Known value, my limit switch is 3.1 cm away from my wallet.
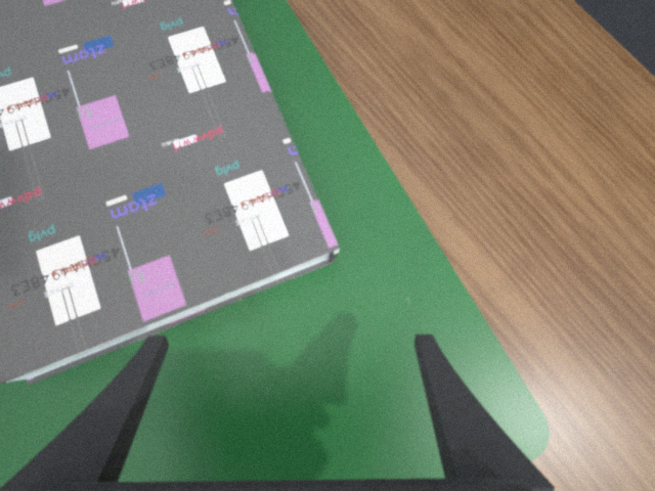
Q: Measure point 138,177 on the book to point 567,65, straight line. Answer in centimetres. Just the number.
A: 20.9
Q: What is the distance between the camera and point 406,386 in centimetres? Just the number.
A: 15.2
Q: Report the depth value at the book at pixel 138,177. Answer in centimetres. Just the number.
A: 13.9
